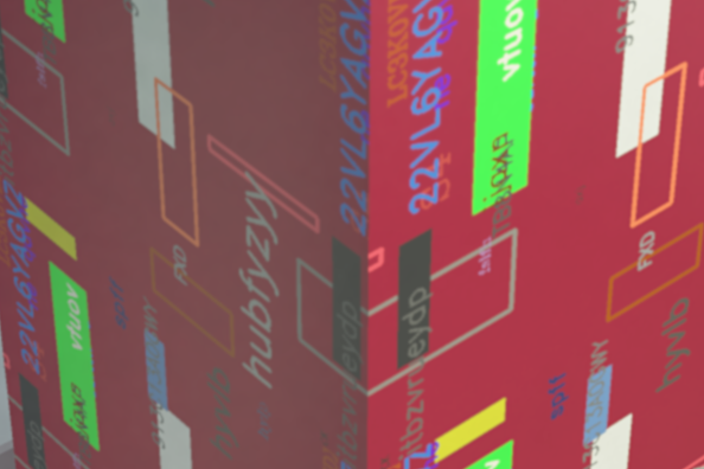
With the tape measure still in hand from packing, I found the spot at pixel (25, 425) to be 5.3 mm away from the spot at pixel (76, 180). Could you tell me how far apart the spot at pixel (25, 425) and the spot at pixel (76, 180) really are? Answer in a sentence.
Roughly 5.3 cm. The 5.3 mm figure must have the wrong number or unit.
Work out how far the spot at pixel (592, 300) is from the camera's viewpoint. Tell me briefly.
Depth: 28 cm.
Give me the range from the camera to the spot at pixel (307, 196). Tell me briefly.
Close to 25.3 cm.
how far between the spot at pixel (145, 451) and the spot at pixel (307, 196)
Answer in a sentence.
It comes to 6.5 cm.
